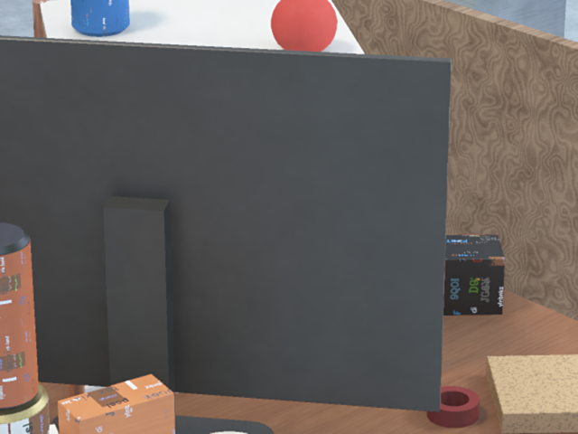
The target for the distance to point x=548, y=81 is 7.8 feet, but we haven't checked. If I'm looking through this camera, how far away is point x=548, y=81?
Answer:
around 8.2 feet
